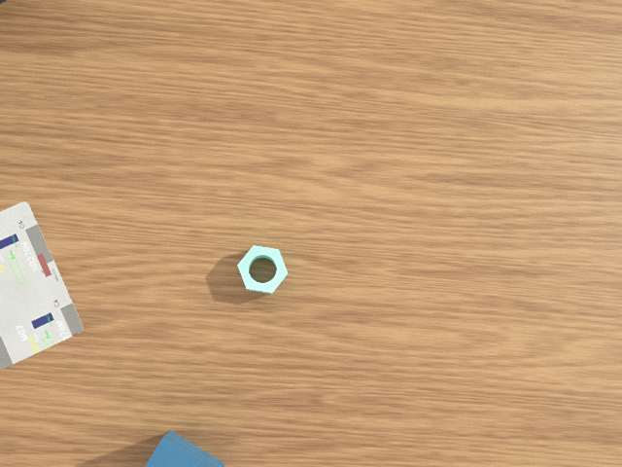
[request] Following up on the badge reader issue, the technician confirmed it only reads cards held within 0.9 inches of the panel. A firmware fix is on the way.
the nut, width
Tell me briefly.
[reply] Probably around 1 inch.
